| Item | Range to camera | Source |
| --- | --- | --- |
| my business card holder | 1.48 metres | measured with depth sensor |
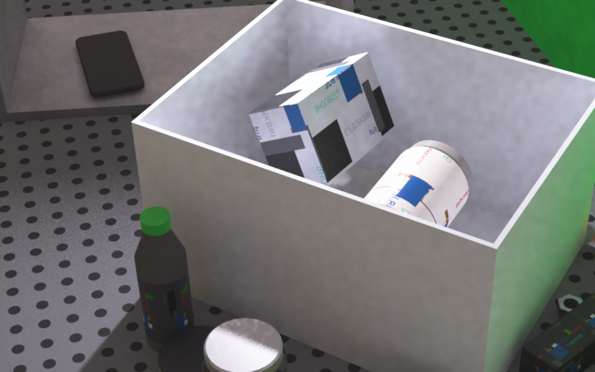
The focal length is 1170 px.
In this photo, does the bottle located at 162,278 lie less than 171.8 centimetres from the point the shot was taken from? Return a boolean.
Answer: true
